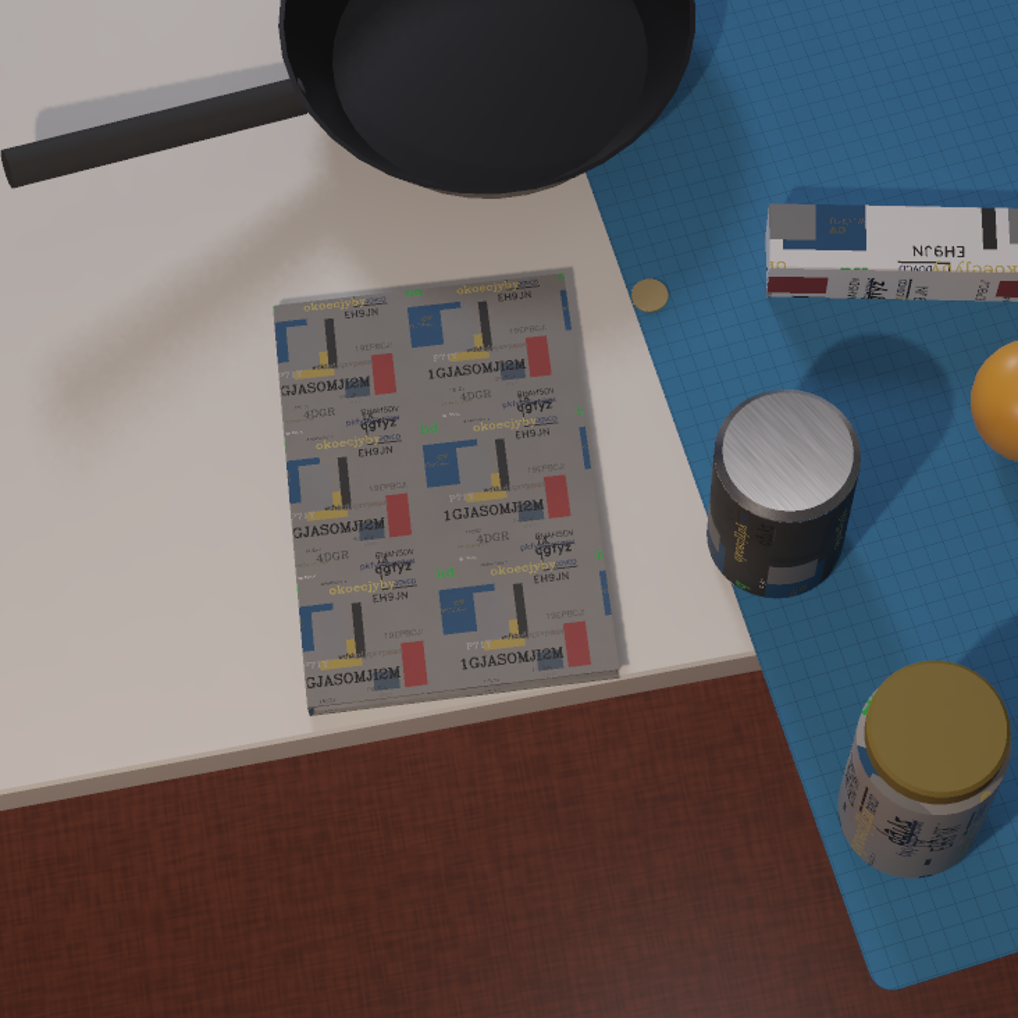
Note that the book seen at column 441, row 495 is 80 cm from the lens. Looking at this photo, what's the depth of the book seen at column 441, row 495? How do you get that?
Distance from the camera ≈ 80.0 cm, as given
So the depth is 80.0 cm.
